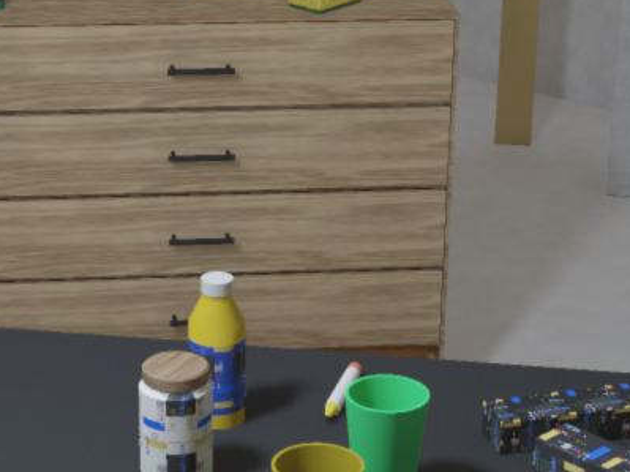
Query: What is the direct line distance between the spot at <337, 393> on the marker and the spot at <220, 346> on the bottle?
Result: Around 0.5 ft.
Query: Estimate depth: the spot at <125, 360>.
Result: Its depth is about 6.7 ft.
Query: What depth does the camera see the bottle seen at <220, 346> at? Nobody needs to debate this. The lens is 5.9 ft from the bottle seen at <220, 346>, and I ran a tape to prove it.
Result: According to the information above, 5.9 ft.
